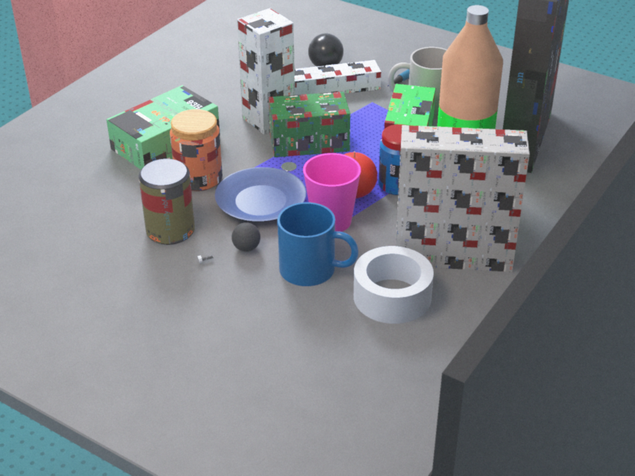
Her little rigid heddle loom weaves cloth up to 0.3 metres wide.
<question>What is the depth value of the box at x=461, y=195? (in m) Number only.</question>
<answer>1.45</answer>
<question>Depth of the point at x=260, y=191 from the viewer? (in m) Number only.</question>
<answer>1.68</answer>
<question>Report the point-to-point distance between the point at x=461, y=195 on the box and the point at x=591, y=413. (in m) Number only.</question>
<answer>0.35</answer>
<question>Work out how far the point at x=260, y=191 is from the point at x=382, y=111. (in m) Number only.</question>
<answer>0.32</answer>
